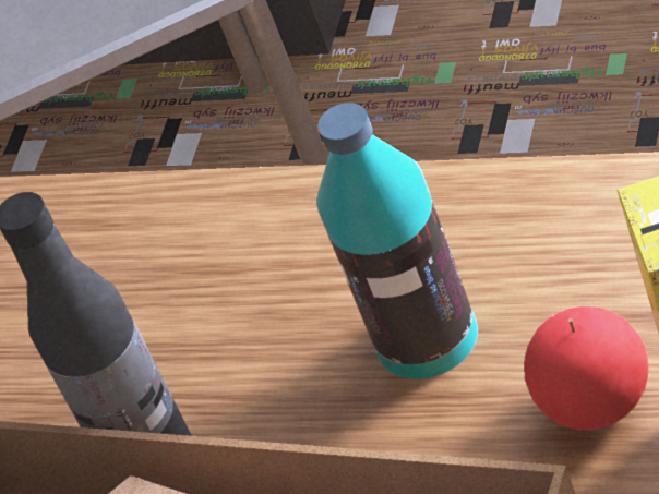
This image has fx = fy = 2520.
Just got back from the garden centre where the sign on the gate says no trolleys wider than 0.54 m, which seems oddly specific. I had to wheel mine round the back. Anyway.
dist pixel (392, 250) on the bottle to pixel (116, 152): 1.57 m
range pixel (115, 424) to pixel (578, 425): 0.28 m
